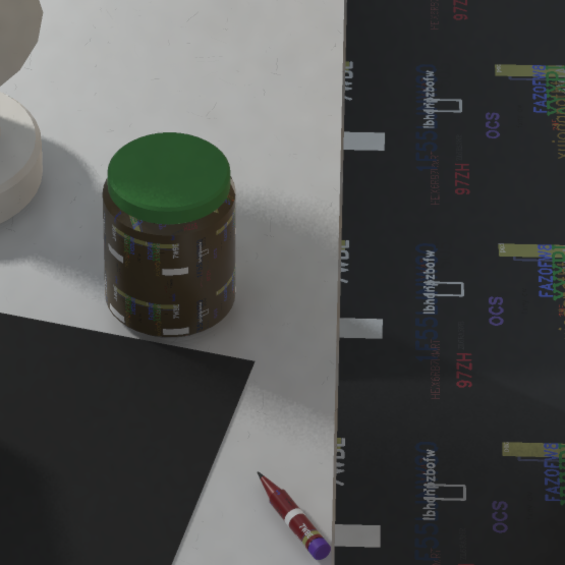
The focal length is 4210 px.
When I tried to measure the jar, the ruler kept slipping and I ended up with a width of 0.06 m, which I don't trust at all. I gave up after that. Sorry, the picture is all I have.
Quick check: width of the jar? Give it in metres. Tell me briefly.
Just about 0.09 m.

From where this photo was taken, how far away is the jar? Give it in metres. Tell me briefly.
2.81 m, roughly.

